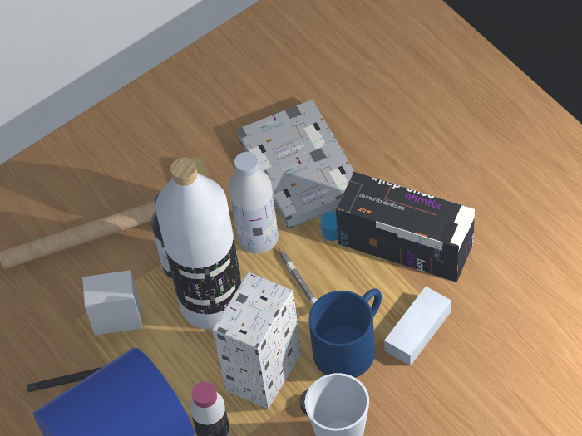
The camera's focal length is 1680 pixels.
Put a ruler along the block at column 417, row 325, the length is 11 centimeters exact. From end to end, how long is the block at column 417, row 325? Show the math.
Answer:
Actual size ≈ 11.0 cm (your figure)
So the length is 11.0 cm.
